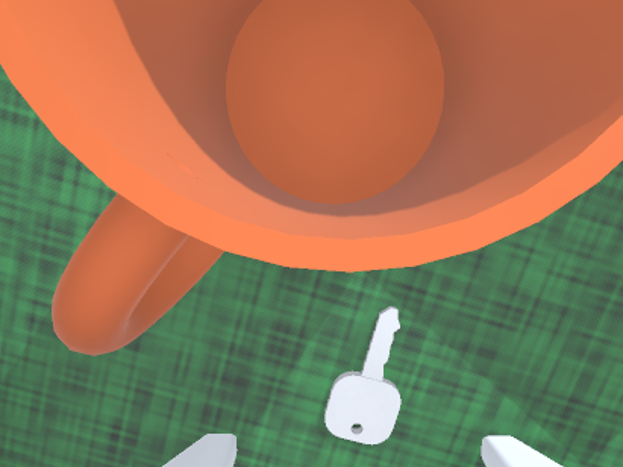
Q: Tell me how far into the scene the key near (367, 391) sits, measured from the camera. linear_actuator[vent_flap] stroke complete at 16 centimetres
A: The distance from the camera to the key near (367, 391) is 12.7 centimetres.
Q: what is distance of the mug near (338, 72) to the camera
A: The mug near (338, 72) sits 11.7 centimetres from the camera.
